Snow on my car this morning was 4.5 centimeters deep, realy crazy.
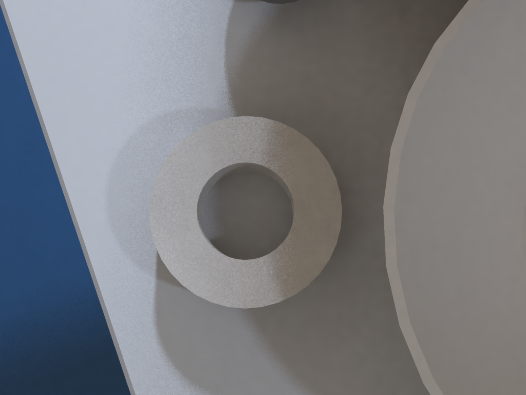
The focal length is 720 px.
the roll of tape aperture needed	6.3 centimeters.
